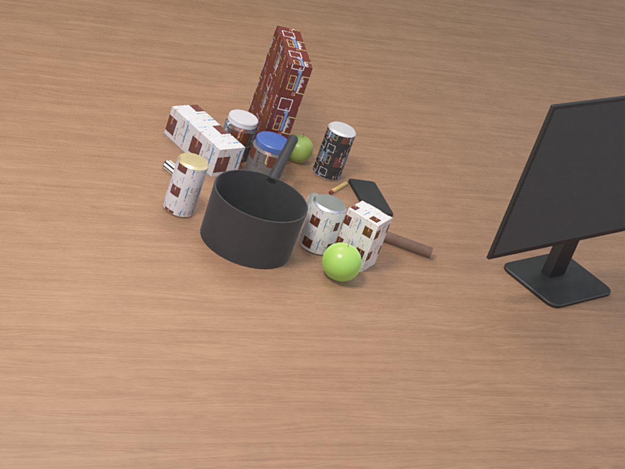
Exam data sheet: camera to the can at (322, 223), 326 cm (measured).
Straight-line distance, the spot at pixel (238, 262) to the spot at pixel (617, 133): 75 cm.
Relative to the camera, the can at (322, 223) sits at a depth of 326 cm.
